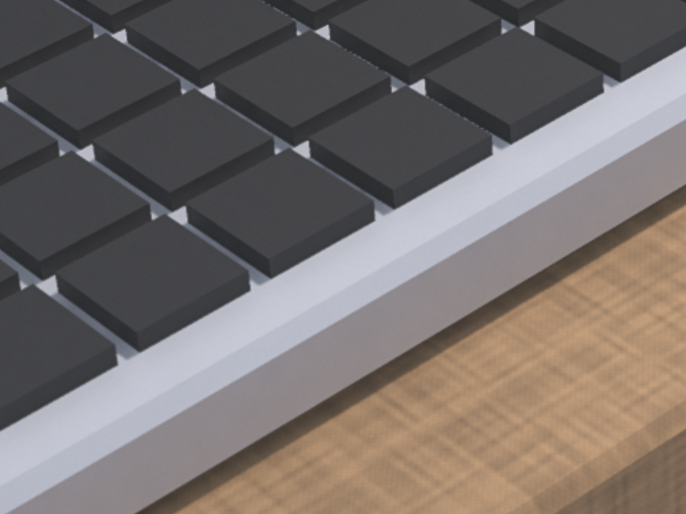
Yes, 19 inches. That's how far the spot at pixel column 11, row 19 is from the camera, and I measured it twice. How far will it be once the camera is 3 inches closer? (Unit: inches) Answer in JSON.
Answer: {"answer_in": 16}
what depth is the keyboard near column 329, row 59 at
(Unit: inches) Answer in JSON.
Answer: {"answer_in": 18.3}
